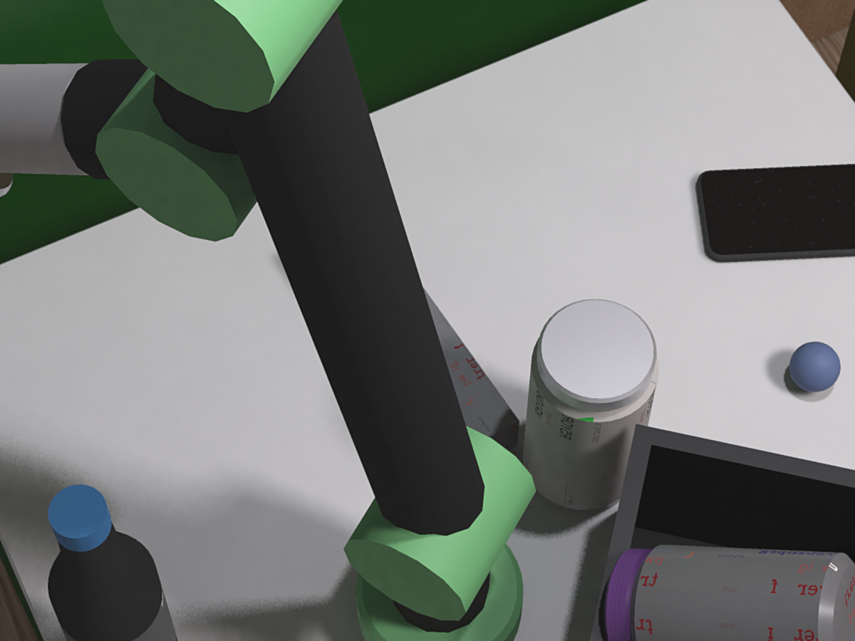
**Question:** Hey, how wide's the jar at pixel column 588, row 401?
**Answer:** 2.8 in.

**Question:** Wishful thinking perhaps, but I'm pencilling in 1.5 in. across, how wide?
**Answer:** 2.8 in.

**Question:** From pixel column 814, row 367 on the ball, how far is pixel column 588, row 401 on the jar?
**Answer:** 8.3 in.

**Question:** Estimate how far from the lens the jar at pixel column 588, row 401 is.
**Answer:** 46.5 in.

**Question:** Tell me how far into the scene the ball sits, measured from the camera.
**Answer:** 52.1 in.

